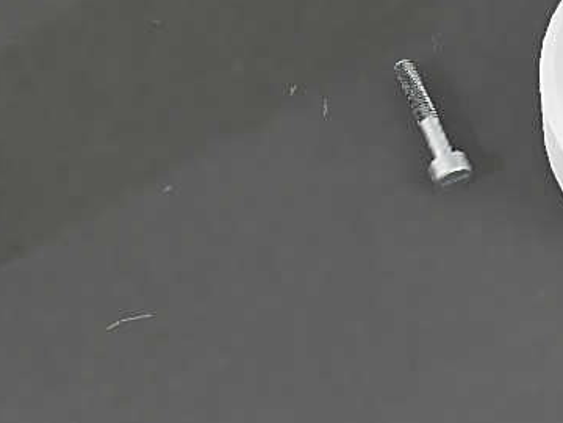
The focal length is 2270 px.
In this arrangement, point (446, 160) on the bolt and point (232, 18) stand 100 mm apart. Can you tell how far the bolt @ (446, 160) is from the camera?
728 mm
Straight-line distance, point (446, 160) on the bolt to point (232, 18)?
100 mm
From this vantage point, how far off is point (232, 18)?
780 mm
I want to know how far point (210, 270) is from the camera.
738 mm
